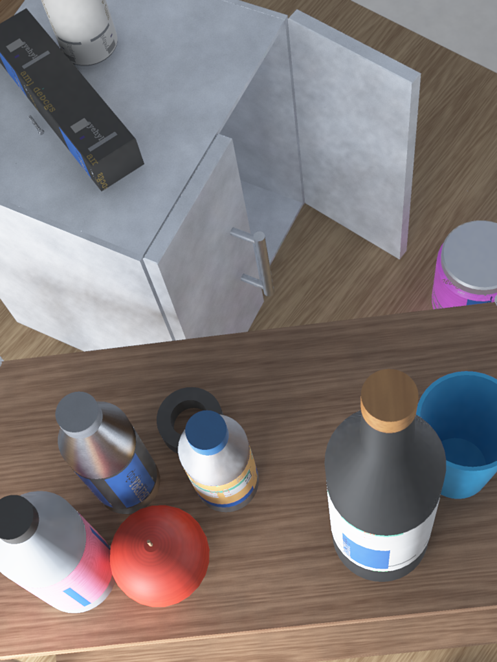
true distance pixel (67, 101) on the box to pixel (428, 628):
0.59 meters.
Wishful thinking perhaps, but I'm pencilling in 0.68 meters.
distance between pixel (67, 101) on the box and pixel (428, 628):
0.59 meters.
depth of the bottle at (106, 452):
0.71 meters.
